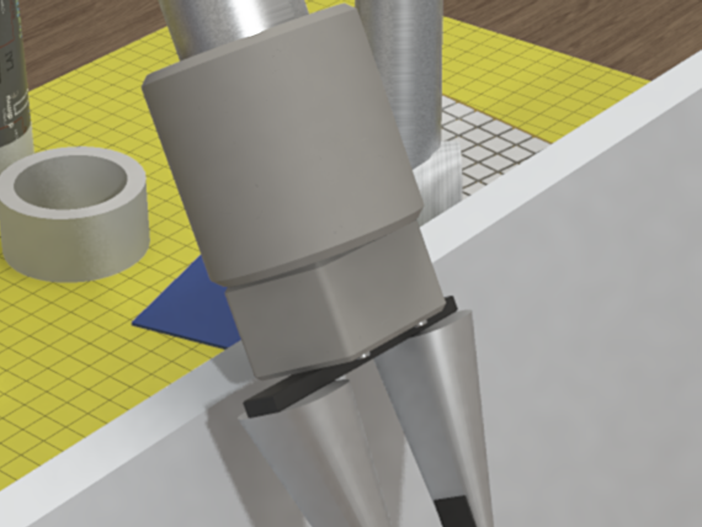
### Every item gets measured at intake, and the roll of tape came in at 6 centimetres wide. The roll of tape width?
6 centimetres

